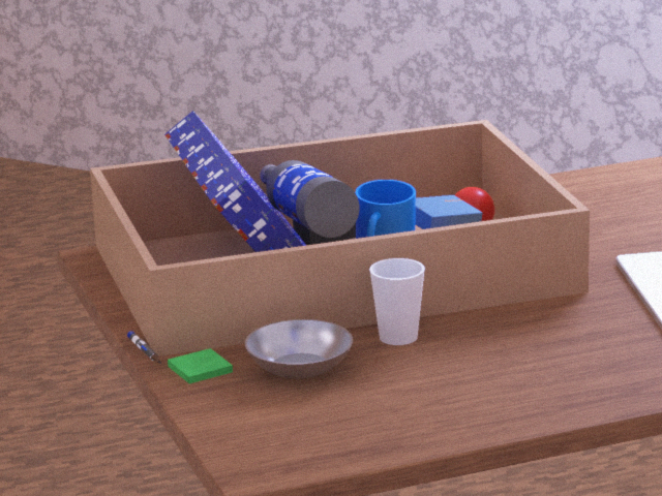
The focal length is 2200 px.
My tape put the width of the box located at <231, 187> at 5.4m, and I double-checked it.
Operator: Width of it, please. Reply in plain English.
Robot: About 0.06m, going by the photo. Is 5.4m a typo?
